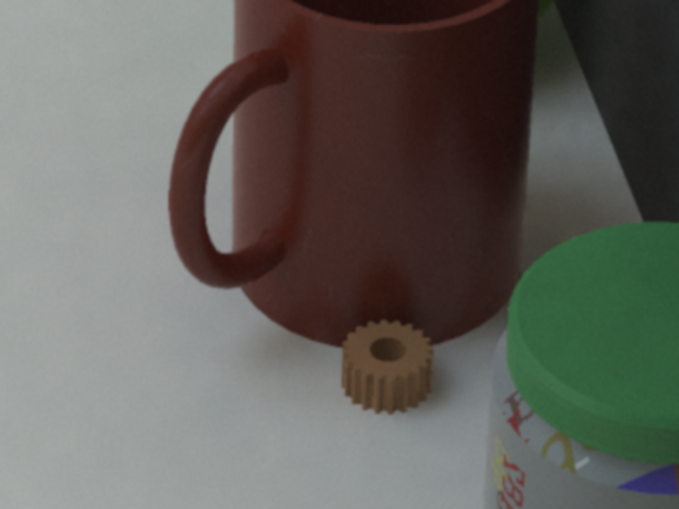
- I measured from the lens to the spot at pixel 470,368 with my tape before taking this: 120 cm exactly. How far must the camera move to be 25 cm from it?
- 95 cm
